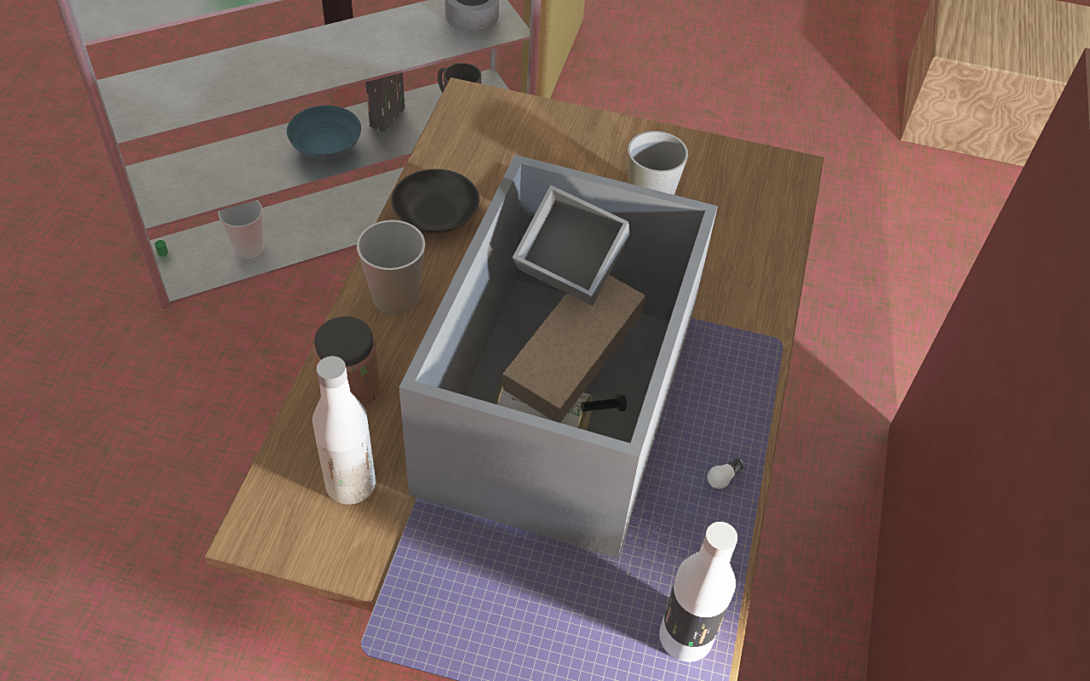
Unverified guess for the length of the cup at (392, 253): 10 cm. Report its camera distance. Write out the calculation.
True span ≈ 12.5 cm
Edge pixels: (390, 220), (390, 314)
Span in pixels = 314 − 220 = 94 px
Focal length ≈ 1120 px
Depth = focal length × true span / span in pixels = 1120 × 12.5 / 94 = 148.9 cm
